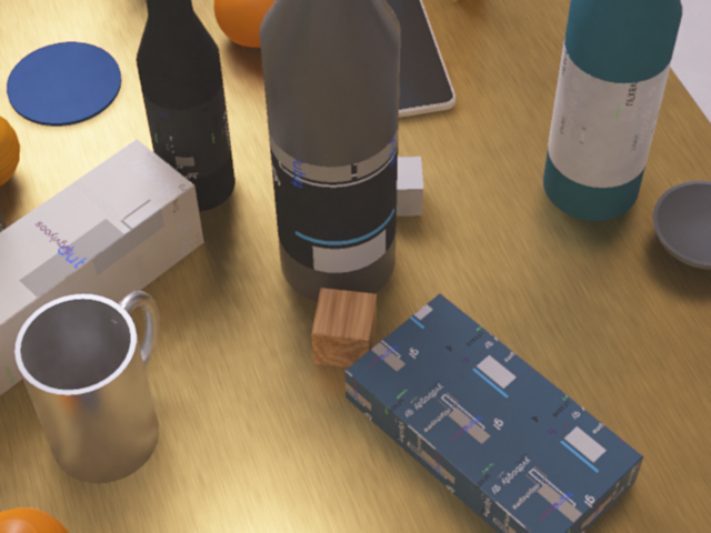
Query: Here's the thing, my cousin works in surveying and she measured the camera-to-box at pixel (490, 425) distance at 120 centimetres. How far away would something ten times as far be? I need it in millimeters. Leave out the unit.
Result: 12000
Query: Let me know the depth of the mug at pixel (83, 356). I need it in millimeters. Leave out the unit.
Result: 1231
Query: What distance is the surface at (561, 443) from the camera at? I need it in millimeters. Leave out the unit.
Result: 1188
